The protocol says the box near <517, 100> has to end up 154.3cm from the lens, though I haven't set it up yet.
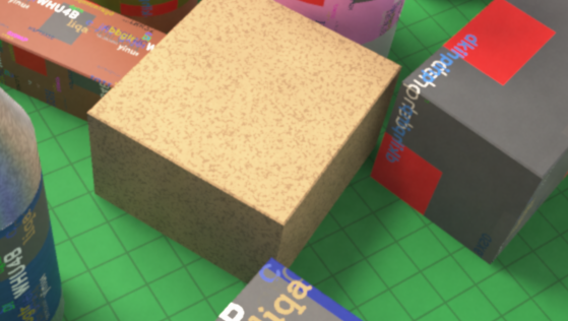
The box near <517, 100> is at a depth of 38.9cm.
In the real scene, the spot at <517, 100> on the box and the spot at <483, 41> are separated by 3.6cm, point to point.
